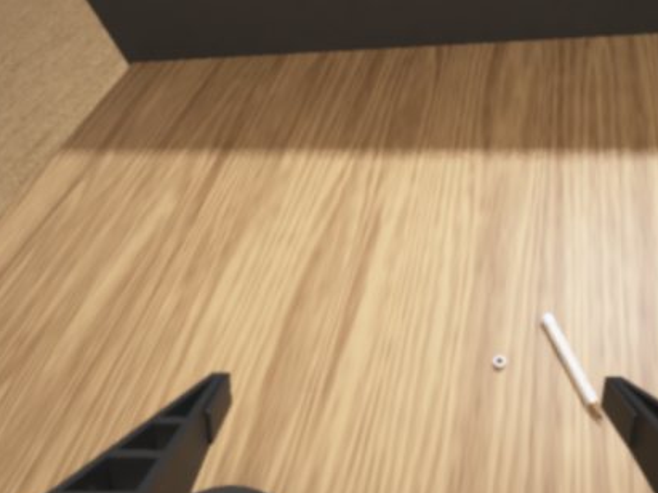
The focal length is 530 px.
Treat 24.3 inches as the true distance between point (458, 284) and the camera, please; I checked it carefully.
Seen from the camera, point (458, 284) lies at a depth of 24.3 inches.
